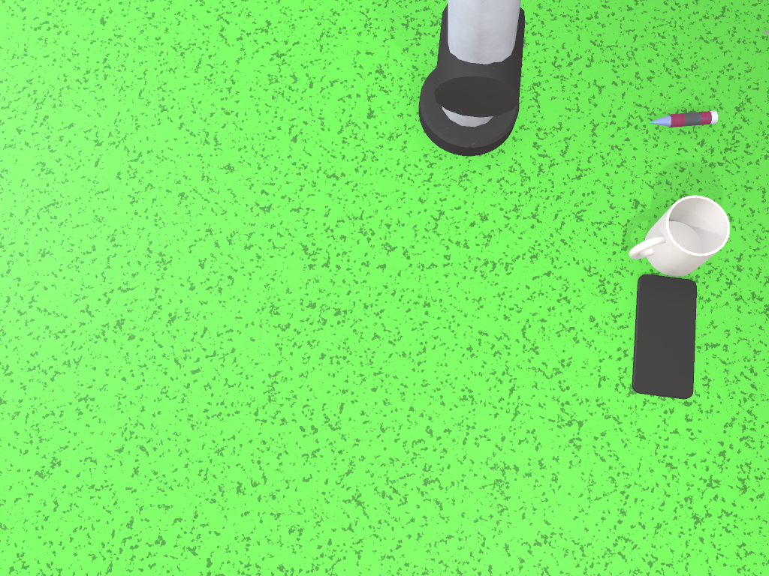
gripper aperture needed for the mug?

About 72 mm.

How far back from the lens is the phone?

About 1101 mm.

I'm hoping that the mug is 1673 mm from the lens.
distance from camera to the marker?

About 1171 mm.

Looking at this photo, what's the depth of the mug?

About 1143 mm.

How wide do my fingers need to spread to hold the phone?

About 75 mm.

